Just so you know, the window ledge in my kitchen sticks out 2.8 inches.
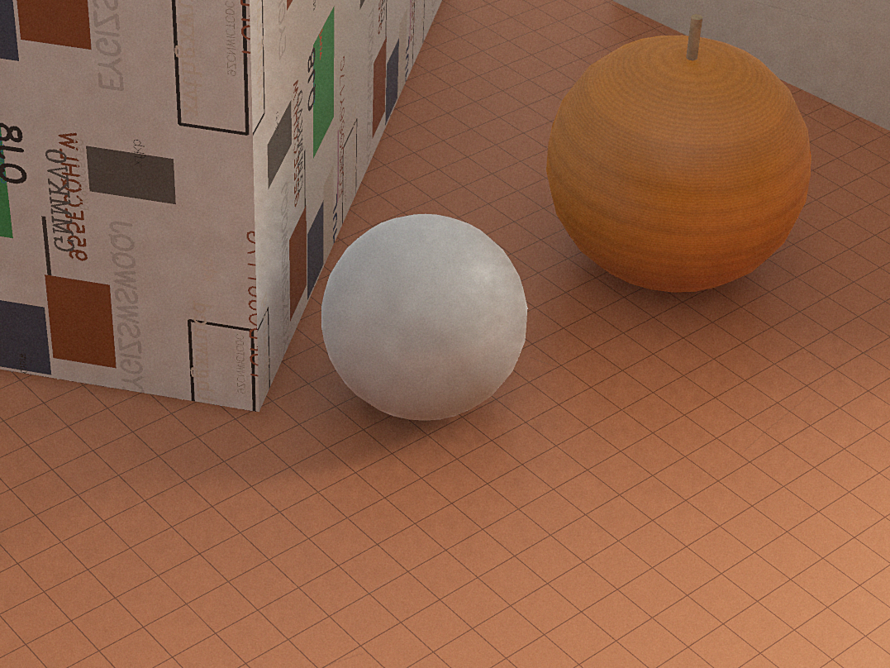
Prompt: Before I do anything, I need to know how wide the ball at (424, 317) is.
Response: 1.6 inches wide.

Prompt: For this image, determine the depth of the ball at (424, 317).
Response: 15.5 inches, roughly.

